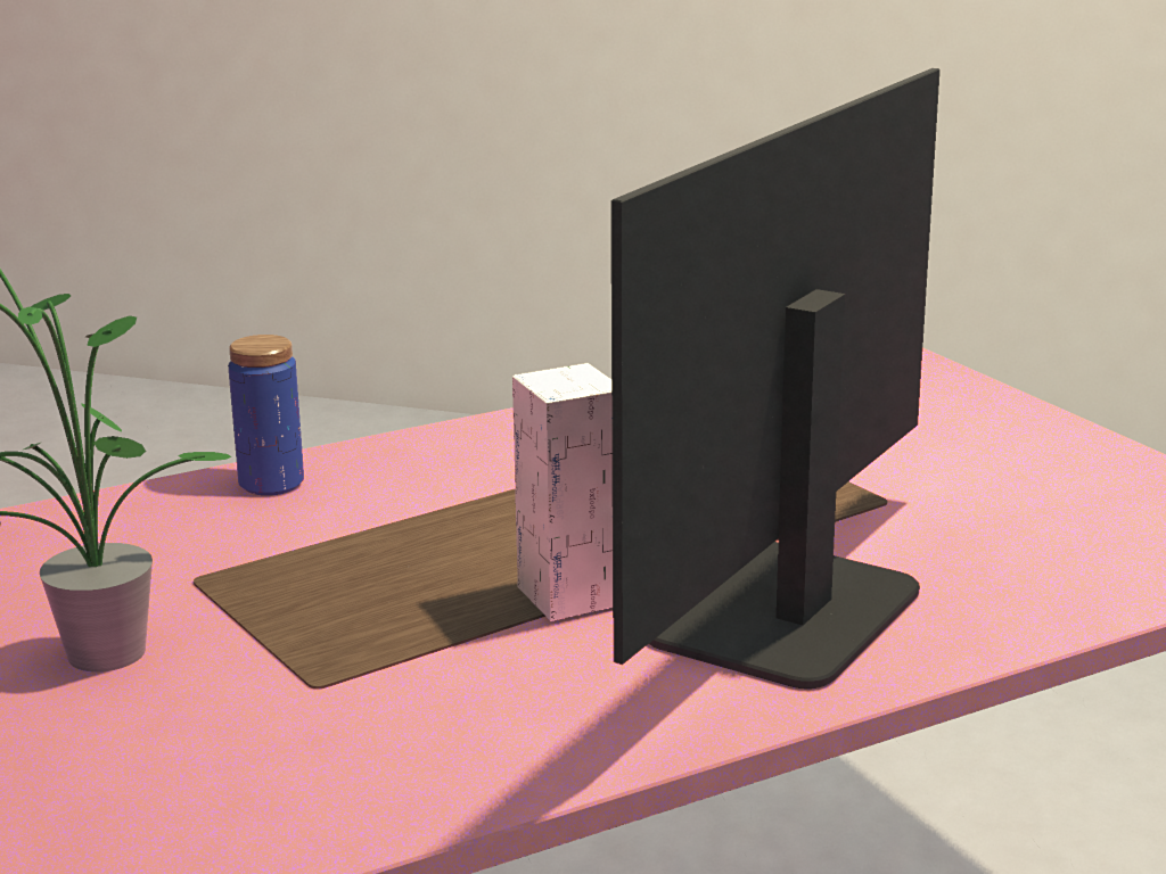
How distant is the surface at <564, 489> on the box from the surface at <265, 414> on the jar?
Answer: 1.3 feet.
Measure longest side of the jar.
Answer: 0.5 feet.
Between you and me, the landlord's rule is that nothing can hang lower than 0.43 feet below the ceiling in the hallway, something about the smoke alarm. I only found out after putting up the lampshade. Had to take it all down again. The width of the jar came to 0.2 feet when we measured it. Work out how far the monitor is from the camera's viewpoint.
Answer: 4.3 feet.
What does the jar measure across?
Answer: 0.2 feet.
